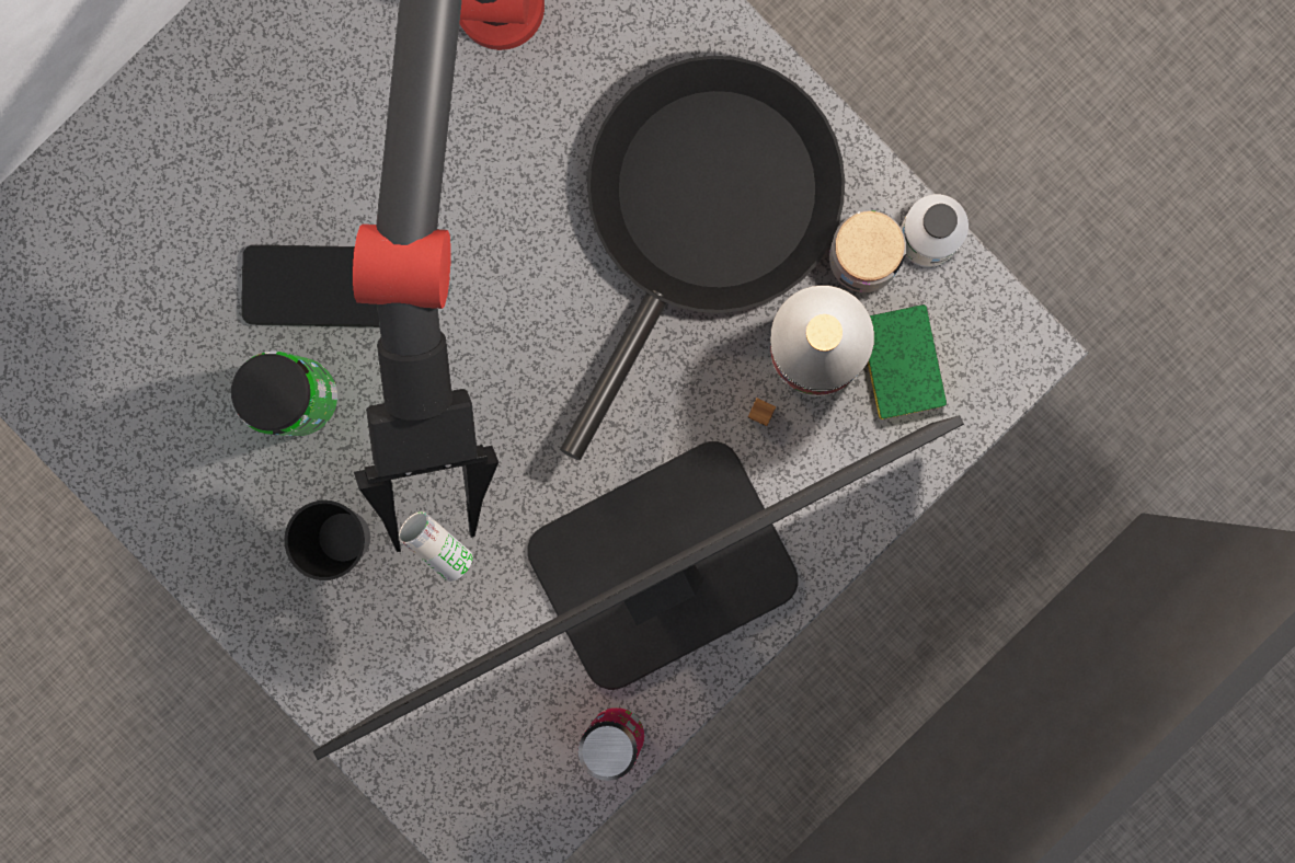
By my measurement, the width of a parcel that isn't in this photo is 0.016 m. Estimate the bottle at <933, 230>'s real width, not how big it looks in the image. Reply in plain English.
Maybe 0.06 m.

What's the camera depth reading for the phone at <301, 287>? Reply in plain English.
It's about 2.36 m away.

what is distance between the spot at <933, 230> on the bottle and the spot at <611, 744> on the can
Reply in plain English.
Just about 0.54 m.

